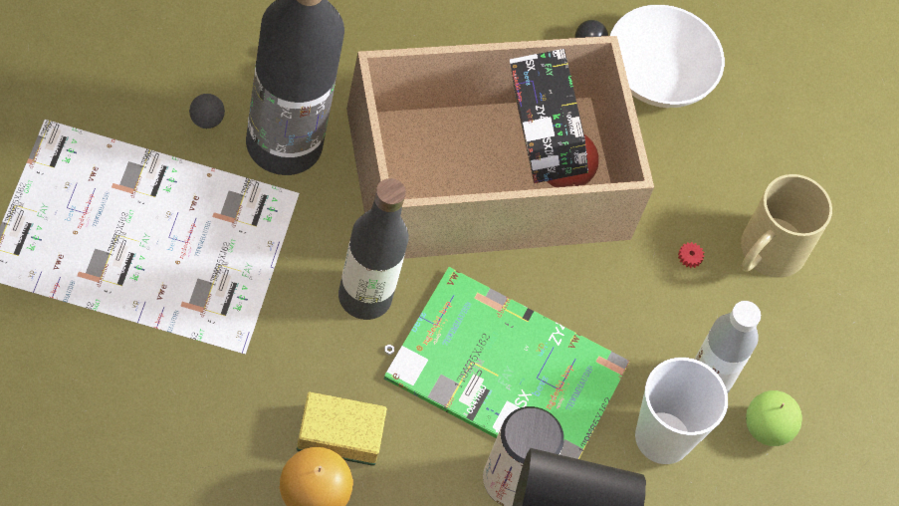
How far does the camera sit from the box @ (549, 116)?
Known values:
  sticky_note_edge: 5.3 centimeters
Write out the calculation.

True span ≈ 13.9 cm
Endpoints: (536, 54), (562, 177)
Span in pixels = √((562 - 536)² + (177 - 54)²) = 126 px
Focal length ≈ 2240 px
Distance from the camera = focal length × true span / span in pixels = 2240 × 13.9 / 126 = 247.1 cm
